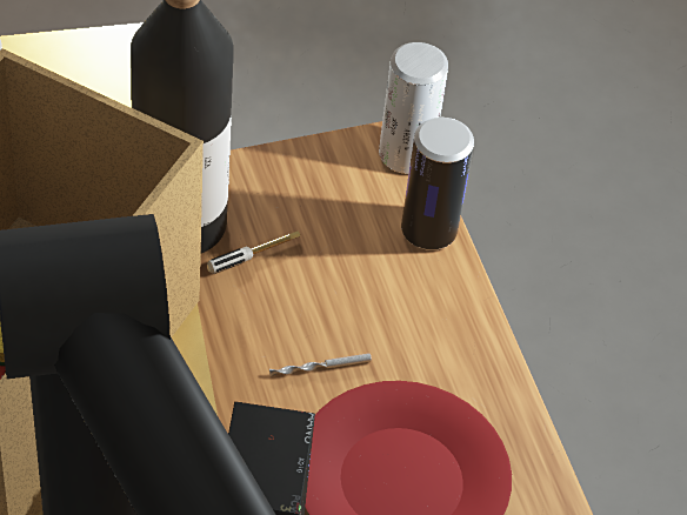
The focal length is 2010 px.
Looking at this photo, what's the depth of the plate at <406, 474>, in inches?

67.7

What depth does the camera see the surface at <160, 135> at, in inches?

65.2

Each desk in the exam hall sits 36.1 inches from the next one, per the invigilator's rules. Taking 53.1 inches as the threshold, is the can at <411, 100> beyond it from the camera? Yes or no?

Yes.

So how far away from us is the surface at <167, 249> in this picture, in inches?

66.2

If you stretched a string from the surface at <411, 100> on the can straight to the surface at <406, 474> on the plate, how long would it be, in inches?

13.8

